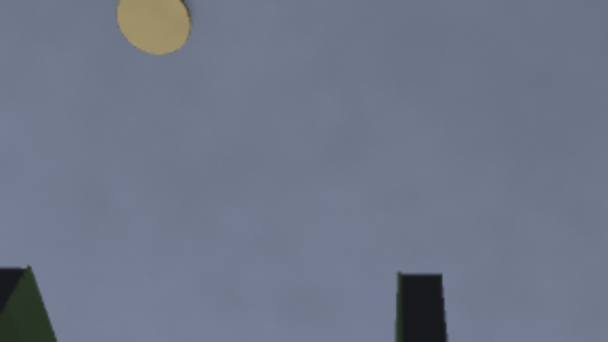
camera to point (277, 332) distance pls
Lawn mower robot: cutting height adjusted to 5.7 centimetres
29.5 centimetres
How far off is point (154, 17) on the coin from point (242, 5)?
2.6 centimetres
